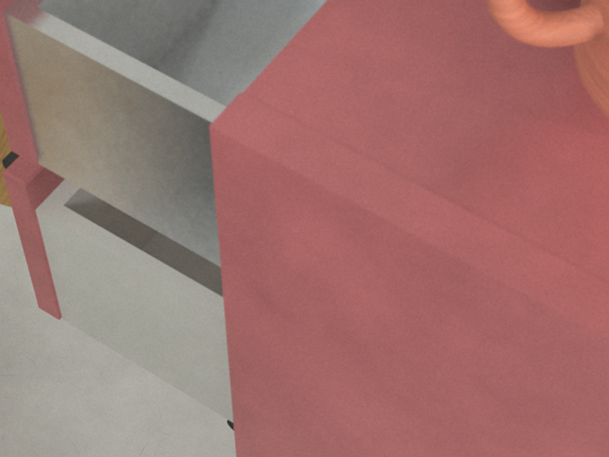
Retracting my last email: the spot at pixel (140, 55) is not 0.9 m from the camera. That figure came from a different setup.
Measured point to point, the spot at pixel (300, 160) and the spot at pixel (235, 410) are 0.17 m apart.
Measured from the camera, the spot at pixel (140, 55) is 0.59 m away.
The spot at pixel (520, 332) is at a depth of 0.41 m.
